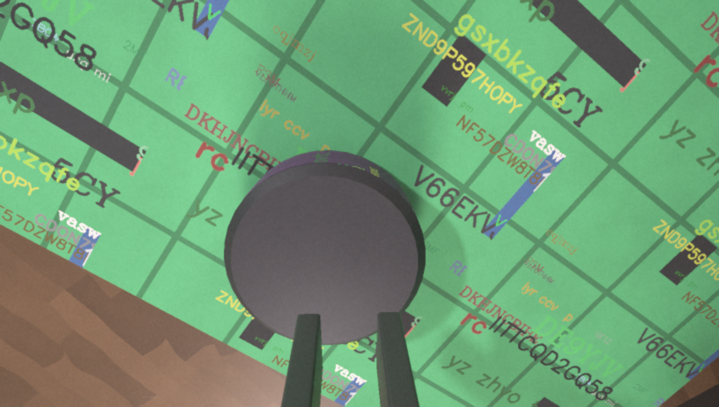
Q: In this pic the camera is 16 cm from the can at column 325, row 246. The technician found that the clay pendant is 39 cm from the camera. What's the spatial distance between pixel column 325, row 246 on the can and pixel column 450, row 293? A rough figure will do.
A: ~9 cm
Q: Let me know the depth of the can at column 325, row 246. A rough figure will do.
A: 16 cm
